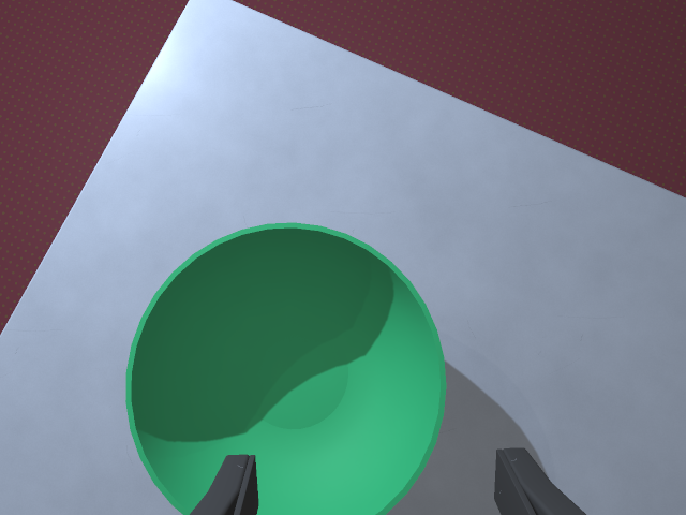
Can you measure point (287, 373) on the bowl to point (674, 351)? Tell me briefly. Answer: 25 cm or so.
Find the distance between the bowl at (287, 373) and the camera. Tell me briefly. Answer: Roughly 32.5 cm.
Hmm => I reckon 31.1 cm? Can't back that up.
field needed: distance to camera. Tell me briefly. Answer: Close to 32.5 cm.
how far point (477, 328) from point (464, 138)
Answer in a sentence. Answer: It's about 13 cm.
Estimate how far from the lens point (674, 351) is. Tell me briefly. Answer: Estimated at 33.5 cm.
